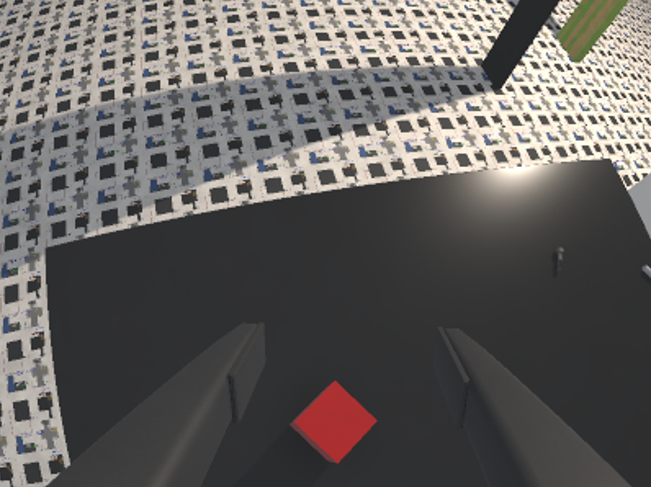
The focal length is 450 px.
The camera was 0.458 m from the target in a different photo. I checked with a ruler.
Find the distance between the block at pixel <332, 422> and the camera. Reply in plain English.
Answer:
Approximately 0.38 m.
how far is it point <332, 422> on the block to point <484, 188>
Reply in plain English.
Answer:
The distance is about 0.382 m.
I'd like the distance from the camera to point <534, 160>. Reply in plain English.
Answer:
Estimated at 1.617 m.
